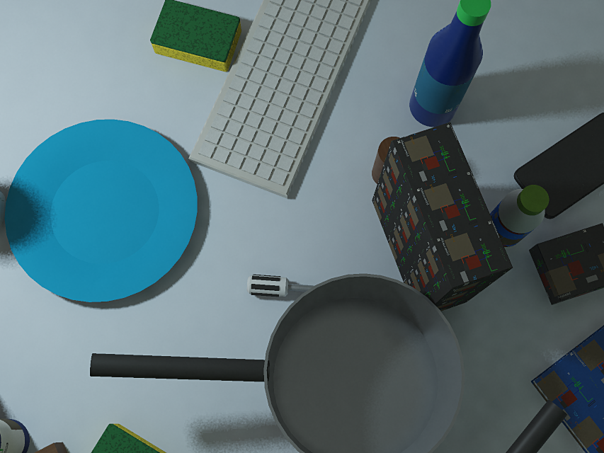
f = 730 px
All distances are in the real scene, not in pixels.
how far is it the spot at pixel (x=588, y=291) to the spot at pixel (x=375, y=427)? 290 millimetres.
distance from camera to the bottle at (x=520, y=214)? 771 millimetres.
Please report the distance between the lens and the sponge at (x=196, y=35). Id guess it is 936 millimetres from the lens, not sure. 912 millimetres.
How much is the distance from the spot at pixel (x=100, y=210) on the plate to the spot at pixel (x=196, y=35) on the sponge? 249 millimetres.
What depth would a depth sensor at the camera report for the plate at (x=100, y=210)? 879 millimetres.
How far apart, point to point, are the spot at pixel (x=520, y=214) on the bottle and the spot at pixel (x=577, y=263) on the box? 123 millimetres.
